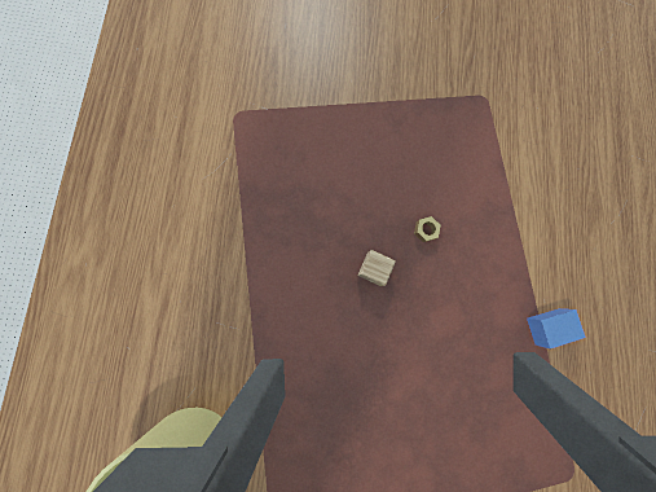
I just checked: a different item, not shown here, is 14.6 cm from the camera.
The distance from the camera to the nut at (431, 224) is 36.3 cm.
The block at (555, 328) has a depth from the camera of 33.2 cm.
